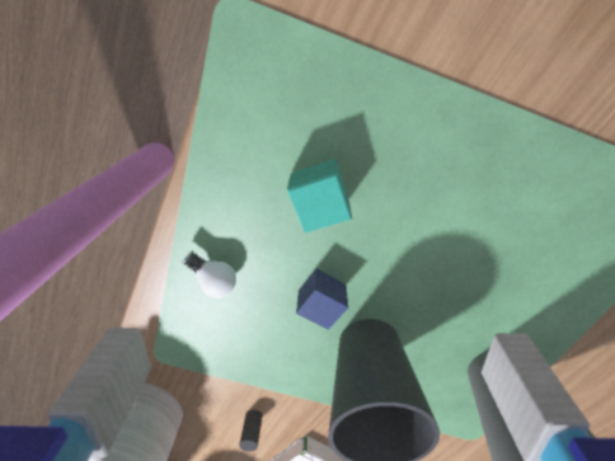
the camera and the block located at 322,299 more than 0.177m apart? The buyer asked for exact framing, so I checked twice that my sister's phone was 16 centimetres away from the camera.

yep

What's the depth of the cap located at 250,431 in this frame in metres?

0.32

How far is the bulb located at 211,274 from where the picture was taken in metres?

0.236

